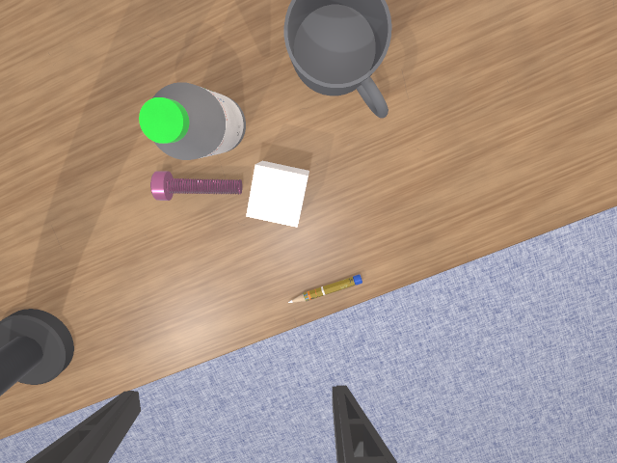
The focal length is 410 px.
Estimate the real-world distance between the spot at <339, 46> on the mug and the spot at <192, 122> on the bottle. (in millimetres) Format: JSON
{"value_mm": 187}
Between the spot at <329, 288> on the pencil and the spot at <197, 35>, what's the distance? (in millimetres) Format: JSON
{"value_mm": 295}
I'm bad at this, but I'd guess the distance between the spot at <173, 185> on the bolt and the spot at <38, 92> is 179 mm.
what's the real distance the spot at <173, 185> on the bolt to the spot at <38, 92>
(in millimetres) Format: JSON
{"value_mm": 171}
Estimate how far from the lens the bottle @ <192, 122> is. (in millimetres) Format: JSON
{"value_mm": 295}
